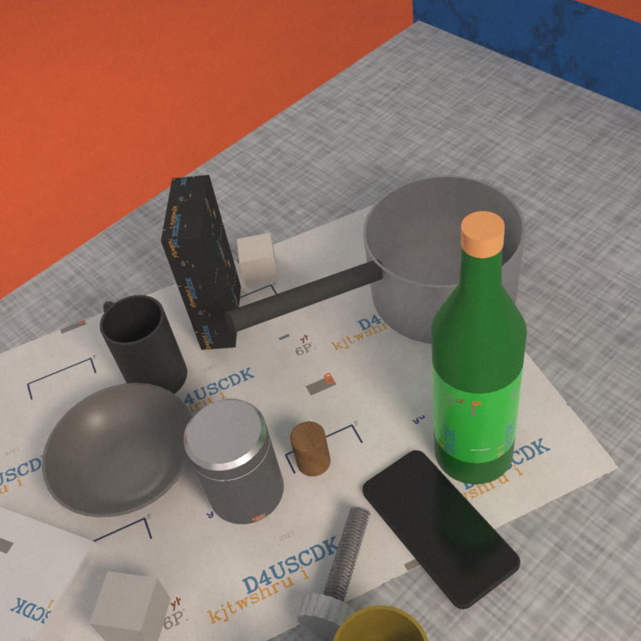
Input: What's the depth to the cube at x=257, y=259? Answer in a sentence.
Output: The depth is 96.1 cm.
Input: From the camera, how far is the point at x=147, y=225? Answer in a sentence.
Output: Its depth is about 108.6 cm.
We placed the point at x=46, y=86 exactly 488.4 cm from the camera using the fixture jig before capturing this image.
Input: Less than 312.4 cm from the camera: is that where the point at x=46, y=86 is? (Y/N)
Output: N
